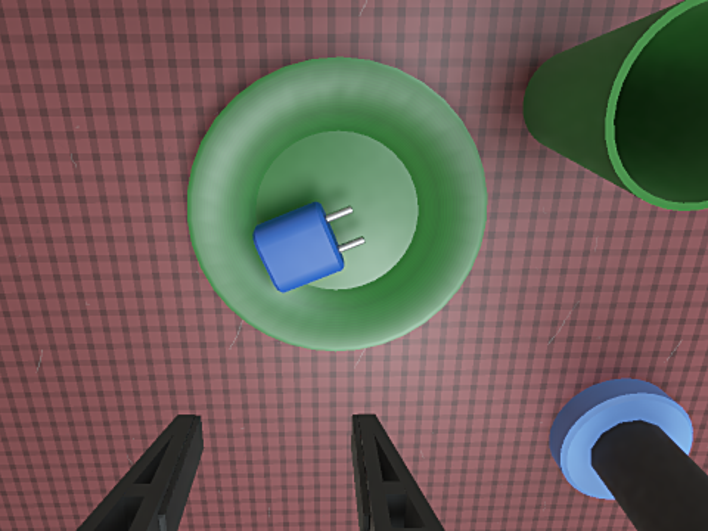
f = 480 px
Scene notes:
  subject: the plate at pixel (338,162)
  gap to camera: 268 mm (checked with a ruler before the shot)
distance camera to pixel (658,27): 164 mm
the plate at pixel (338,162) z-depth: 268 mm
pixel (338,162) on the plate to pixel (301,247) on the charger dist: 54 mm
